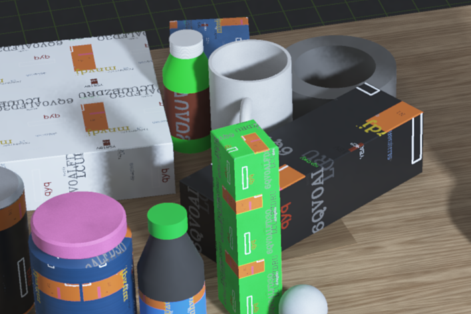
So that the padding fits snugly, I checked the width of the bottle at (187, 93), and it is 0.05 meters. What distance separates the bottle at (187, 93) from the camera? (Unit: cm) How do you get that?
Actual span ≈ 5.0 cm (from the question)
Edges: (164, 92), (209, 90)
Span in the image = √((209 − 164)² + (92 − 90)²) = 45 px
Focal length ≈ 2230 px
Distance from the camera = focal length × actual span / span in the image = 2230 × 5.0 / 45 = 247.8 cm
